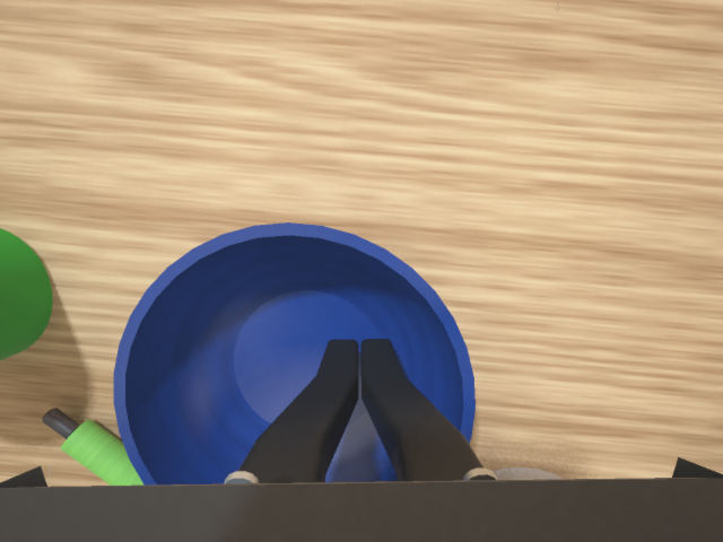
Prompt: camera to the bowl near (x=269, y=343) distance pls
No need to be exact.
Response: Seen from the camera, the bowl near (x=269, y=343) lies at a depth of 14 centimeters.

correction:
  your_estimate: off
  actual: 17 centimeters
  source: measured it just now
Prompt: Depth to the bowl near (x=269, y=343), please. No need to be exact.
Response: The distance between the lens and the bowl near (x=269, y=343) is 17 centimeters.

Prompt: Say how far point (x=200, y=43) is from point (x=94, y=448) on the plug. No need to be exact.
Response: Point (x=94, y=448) on the plug and point (x=200, y=43) are 16 centimeters apart.

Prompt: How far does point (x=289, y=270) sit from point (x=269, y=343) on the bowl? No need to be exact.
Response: The vector from point (x=269, y=343) on the bowl to point (x=289, y=270) has a length of 3 centimeters.

